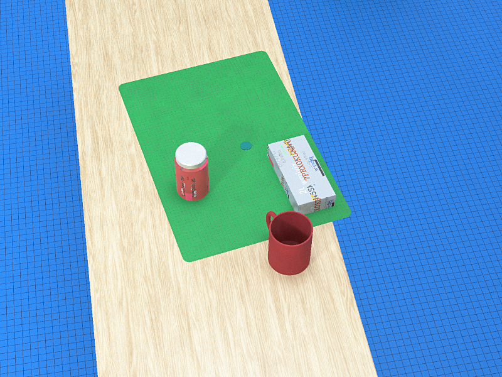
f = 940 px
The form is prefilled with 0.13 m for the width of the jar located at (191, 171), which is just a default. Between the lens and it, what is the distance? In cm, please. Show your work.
Physical size ≈ 6.9 cm
Endpoints: (175, 172), (208, 170)
Size in pixels = √((208 − 175)² + (172 − 170)²) = 33 px
Distance = focal length × physical size / size in pixels = 940 × 6.9 / 33 = 196.5 cm
